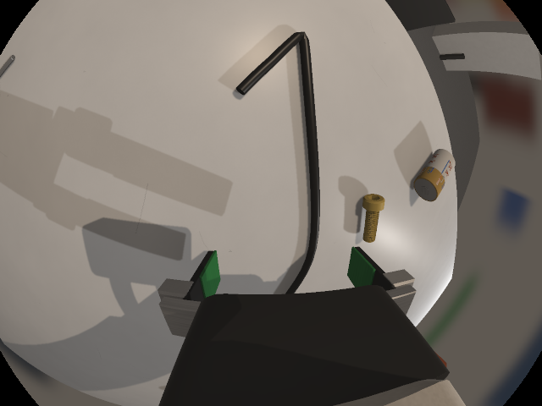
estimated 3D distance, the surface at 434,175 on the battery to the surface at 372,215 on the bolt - 0.097 m.
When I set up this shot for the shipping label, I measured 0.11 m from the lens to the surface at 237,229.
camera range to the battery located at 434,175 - 0.139 m.
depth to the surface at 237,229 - 0.11 m.
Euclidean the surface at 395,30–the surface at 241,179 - 0.194 m.
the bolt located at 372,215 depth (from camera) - 0.132 m.
